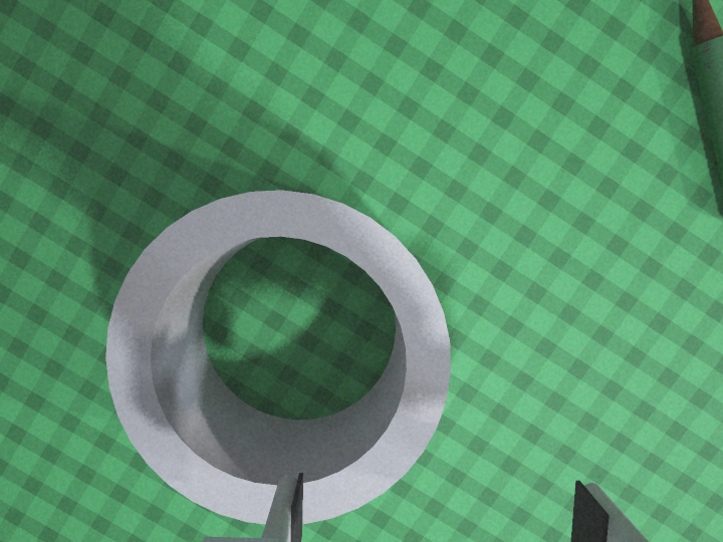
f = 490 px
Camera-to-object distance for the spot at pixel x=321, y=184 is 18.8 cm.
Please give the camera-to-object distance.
18.8 cm

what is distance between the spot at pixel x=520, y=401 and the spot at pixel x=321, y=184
11.7 cm

